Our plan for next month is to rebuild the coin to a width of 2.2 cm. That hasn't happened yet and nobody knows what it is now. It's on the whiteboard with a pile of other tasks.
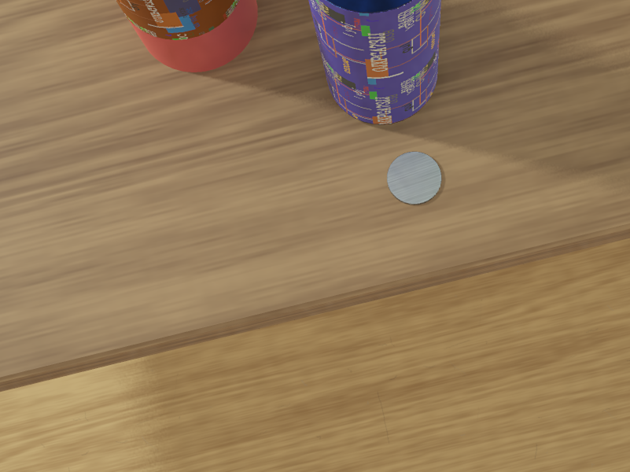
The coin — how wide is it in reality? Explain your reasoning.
Distance from the camera ≈ 50.0 cm
Edges: (387, 178), (441, 178)
Size in pixels = 441 - 387 = 54 px
Focal length ≈ 1070 px
True size = distance from the camera · size in pixels / focal length = 50.0 · 54 / 1070 = 2.5 cm
